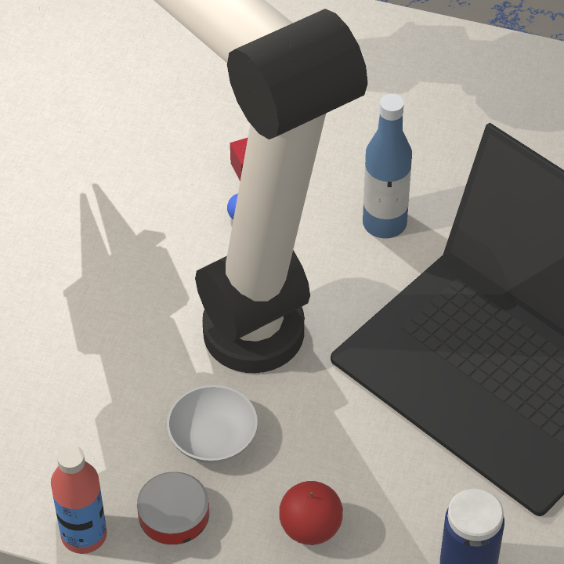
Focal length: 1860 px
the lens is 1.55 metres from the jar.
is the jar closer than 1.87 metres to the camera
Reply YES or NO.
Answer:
YES
